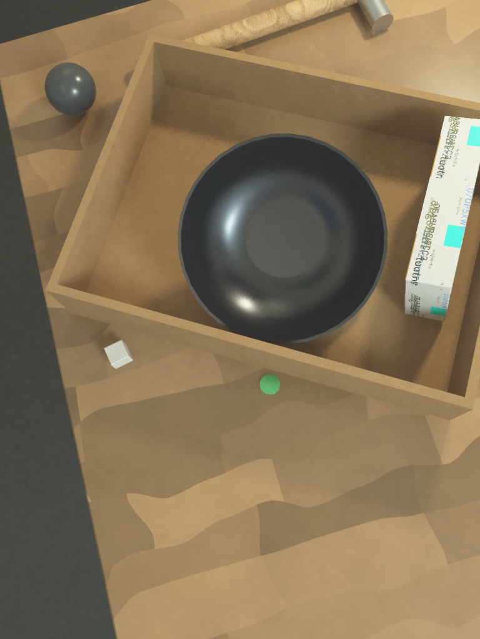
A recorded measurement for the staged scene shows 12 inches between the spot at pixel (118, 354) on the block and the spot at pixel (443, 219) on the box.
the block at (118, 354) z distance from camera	22 inches
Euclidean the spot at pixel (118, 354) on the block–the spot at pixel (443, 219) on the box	12 inches
